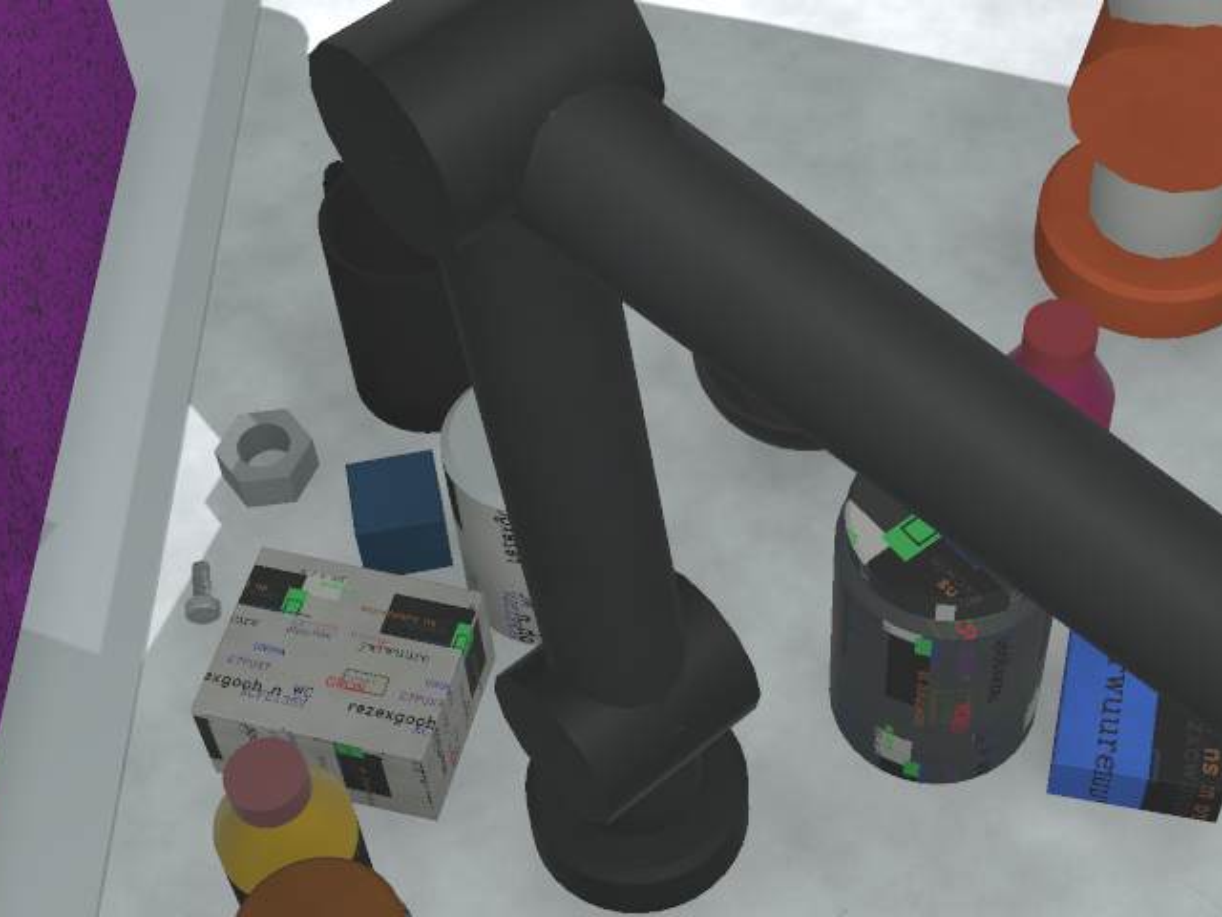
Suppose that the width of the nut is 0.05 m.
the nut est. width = 0.05 m
